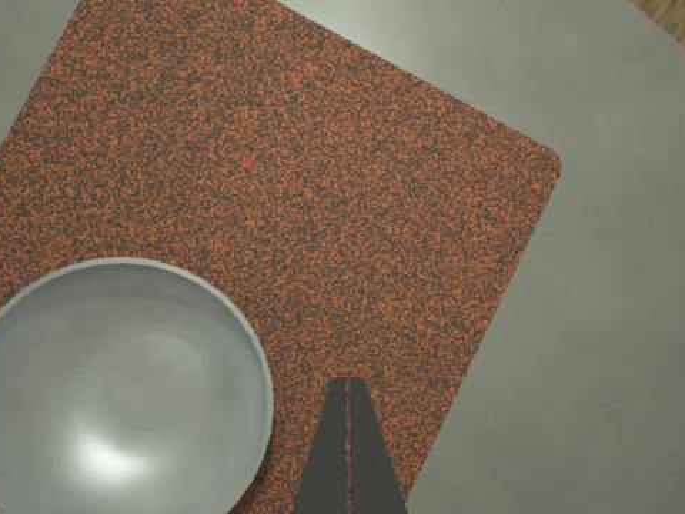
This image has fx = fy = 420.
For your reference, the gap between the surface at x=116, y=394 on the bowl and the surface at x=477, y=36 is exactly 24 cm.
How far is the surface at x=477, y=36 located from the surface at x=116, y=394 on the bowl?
24 cm.
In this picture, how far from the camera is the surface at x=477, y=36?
21 cm.
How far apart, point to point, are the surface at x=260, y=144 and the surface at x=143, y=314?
9 cm.
